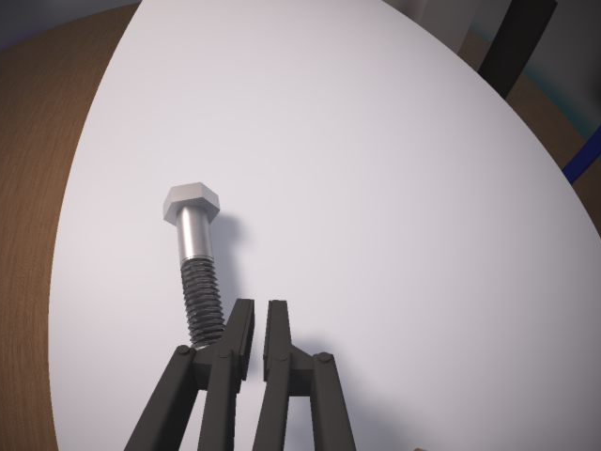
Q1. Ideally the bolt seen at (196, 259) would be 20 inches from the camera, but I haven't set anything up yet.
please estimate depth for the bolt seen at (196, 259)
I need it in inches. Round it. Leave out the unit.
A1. 6

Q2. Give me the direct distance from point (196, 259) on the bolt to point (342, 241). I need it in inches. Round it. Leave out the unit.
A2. 4

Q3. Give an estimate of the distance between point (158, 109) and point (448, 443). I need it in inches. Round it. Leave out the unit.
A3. 14

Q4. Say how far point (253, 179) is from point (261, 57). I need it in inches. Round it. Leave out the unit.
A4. 8

